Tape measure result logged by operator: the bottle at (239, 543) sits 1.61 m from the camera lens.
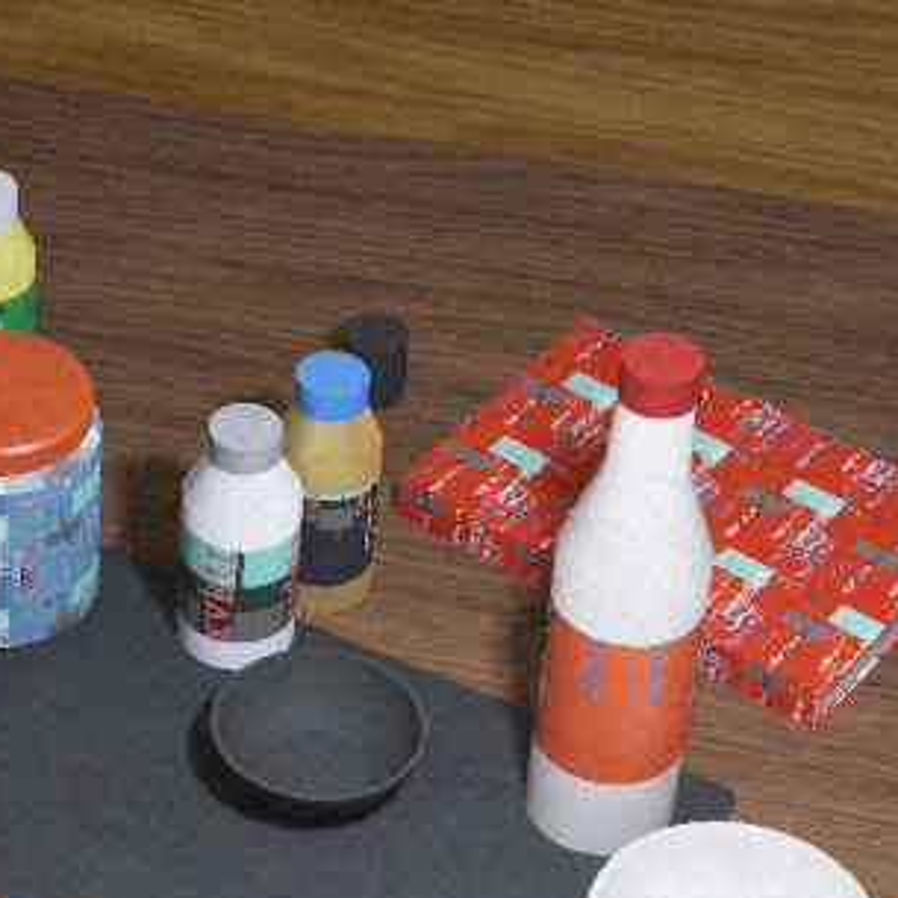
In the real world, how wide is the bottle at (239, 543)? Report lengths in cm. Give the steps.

Depth = 161.0 cm (from the question)
Endpoints: (180, 532), (298, 539)
Span in pixels = √((298 − 180)² + (539 − 532)²) = 118 px
Focal length ≈ 3940 px
Real span = depth × span in pixels ÷ focal length = 161.0 × 118 ÷ 3940 = 4.8 cm
